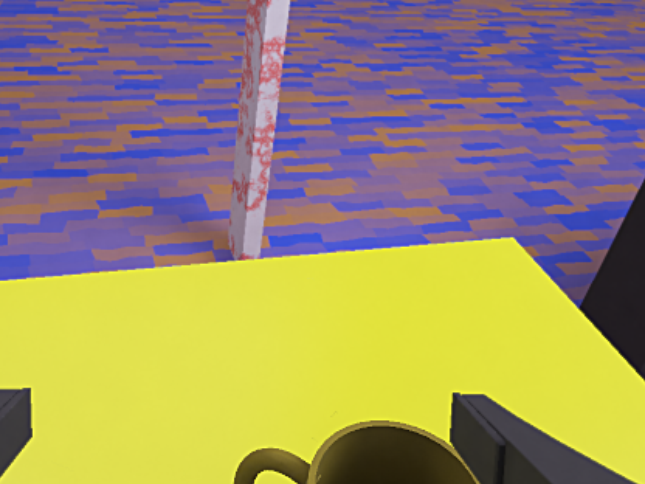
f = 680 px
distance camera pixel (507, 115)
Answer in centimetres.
281

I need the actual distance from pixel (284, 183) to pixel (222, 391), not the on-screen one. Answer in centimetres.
172.1

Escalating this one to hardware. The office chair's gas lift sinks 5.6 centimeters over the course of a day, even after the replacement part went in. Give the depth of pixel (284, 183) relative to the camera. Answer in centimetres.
214.1

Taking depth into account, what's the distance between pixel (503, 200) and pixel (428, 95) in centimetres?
79.3

